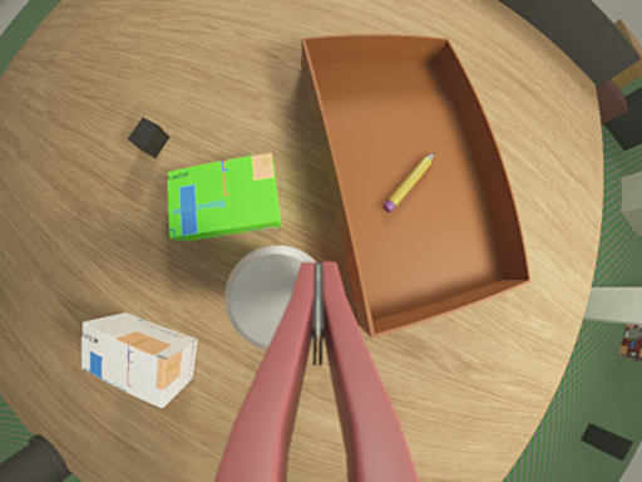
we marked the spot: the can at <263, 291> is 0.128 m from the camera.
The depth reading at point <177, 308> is 0.251 m.
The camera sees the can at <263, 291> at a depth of 0.128 m.
